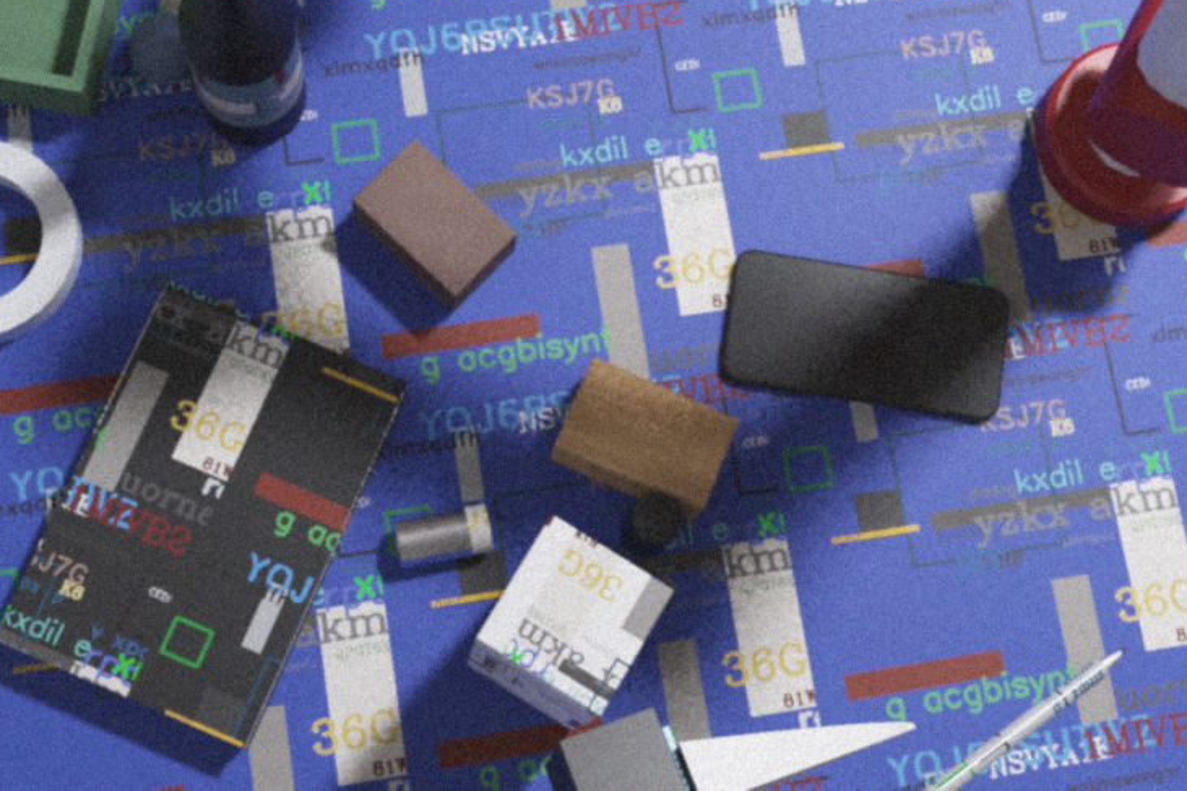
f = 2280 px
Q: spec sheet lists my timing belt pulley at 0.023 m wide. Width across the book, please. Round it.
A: approx. 0.15 m
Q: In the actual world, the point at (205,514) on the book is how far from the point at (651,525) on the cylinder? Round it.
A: approx. 0.24 m
